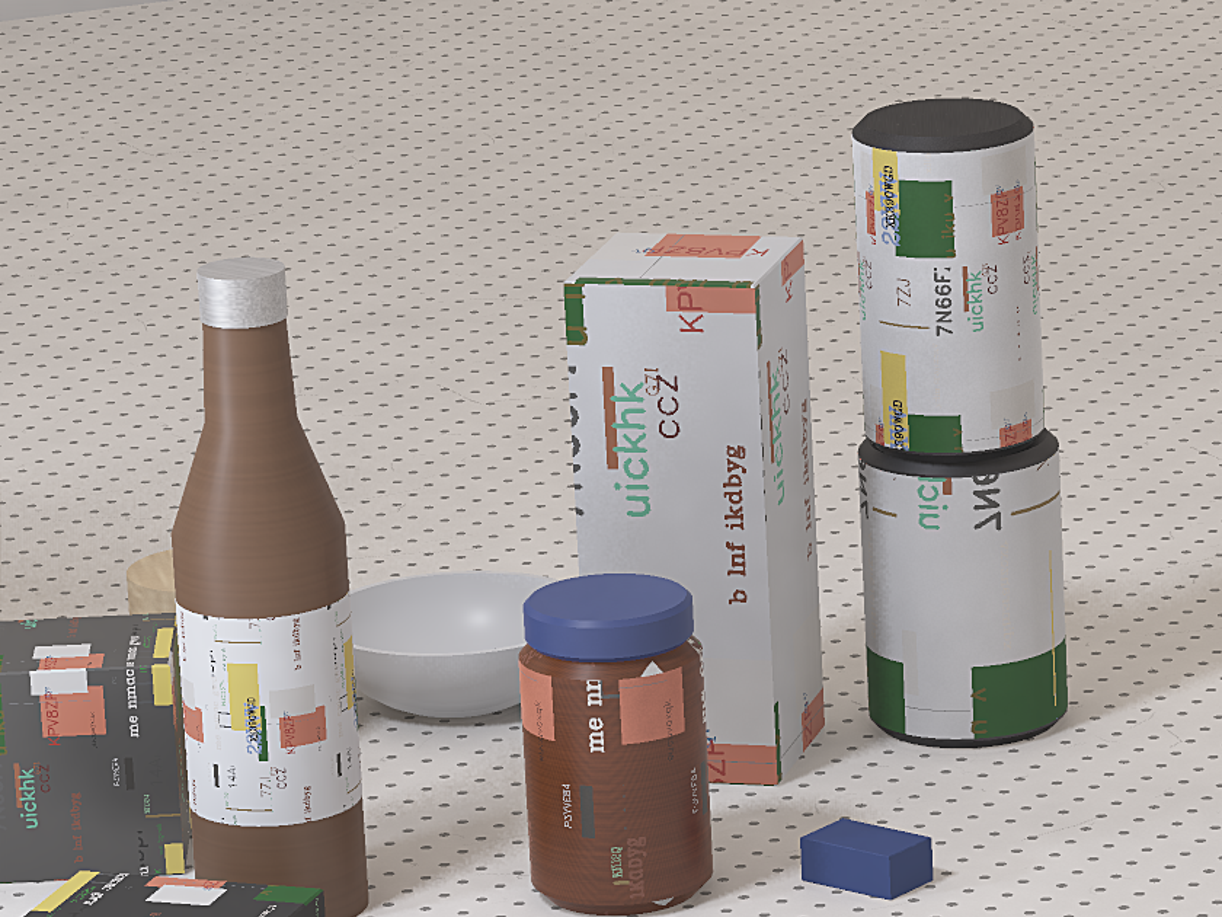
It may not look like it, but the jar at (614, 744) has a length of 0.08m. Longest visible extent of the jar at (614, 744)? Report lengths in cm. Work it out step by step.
Actual size ≈ 8.0 cm, as given
No estimate is needed, so the answer is 8.0 cm.
